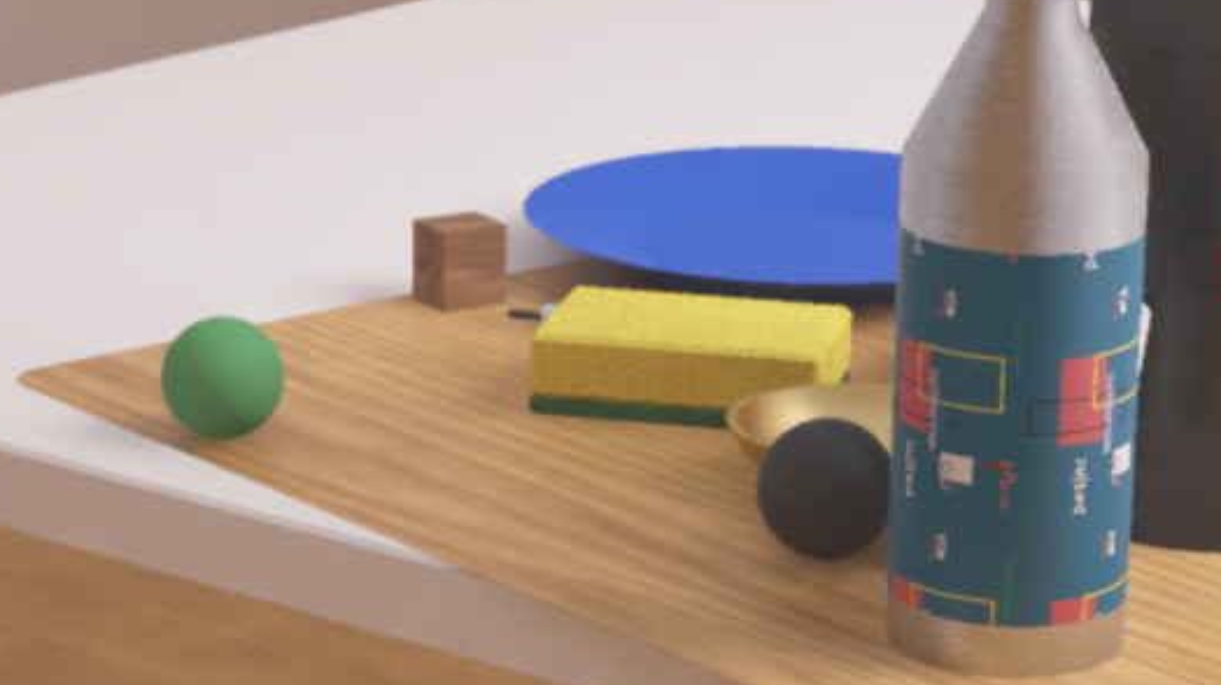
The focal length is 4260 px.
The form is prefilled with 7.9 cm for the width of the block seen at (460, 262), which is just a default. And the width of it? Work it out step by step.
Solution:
Distance from the camera ≈ 153.7 cm
Edge pixels: (413, 262), (504, 262)
Span in the image = 504 - 413 = 91 px
Physical span = distance from the camera · span in the image / focal length = 153.7 · 91 / 4260 = 3.3 cm
